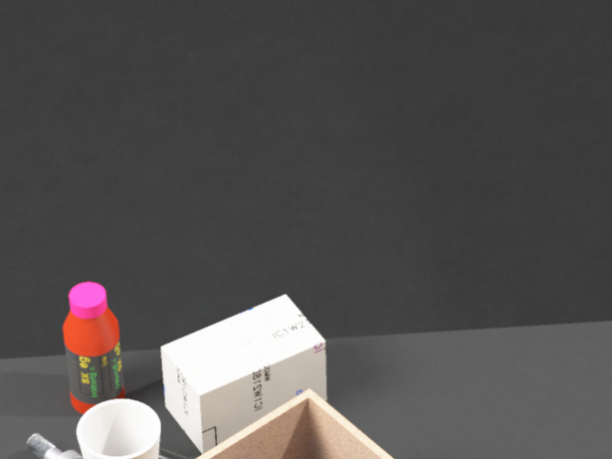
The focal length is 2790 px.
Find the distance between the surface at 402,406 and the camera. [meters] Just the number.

2.39

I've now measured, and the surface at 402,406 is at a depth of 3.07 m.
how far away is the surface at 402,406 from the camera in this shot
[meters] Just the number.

3.07

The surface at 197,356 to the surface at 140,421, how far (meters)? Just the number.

0.11

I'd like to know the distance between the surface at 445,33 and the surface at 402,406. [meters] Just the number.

2.07

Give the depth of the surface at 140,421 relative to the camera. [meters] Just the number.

2.93

